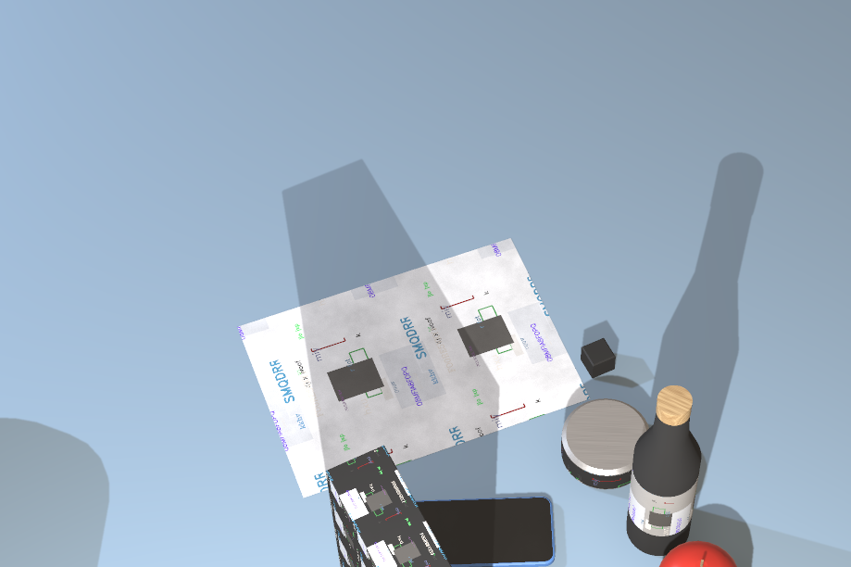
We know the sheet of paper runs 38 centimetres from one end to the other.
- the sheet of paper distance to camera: 255 centimetres
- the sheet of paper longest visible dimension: 38 centimetres
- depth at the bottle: 225 centimetres
